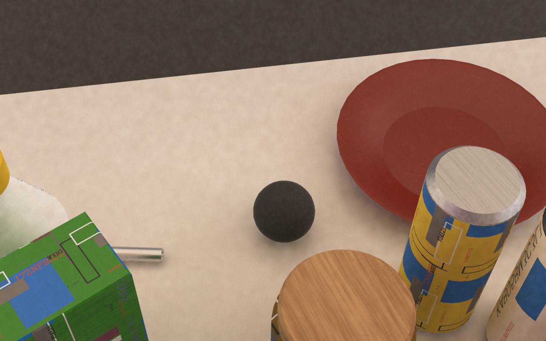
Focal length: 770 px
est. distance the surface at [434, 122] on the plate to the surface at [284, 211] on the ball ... 16.8 cm
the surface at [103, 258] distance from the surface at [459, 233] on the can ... 18.9 cm
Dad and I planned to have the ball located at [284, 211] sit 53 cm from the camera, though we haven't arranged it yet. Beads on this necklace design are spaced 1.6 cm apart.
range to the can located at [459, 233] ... 40.7 cm
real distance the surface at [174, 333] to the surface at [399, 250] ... 16.5 cm
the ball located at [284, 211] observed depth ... 51.1 cm
